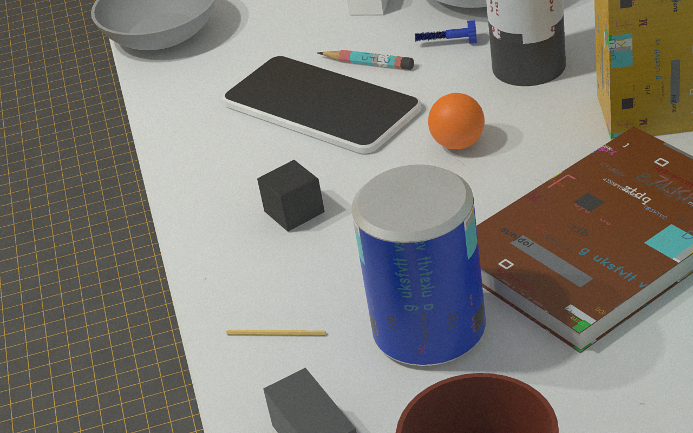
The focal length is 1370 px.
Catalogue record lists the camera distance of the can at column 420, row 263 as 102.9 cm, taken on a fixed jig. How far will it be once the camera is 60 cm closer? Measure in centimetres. 42.9 cm.
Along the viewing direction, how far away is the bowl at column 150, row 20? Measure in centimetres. 160.1 cm.
